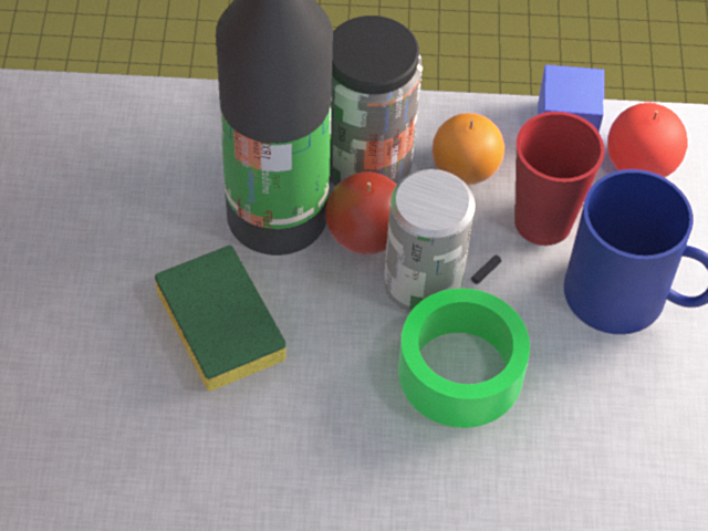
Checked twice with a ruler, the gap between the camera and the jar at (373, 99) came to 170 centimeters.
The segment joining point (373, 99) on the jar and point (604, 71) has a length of 198 centimeters.
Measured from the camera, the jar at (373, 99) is 170 centimeters away.
